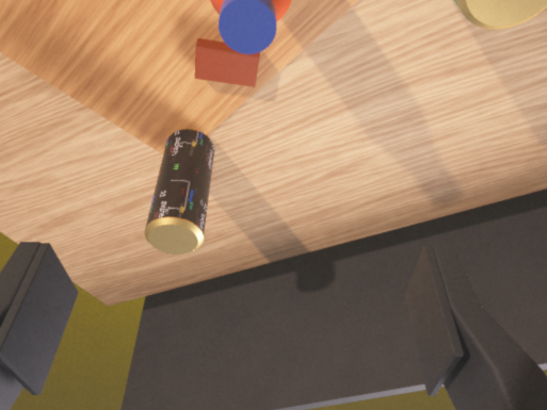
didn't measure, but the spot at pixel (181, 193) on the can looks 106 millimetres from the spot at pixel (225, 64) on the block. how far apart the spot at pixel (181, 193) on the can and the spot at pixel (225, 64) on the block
125 millimetres

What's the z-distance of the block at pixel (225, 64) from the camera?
405 millimetres

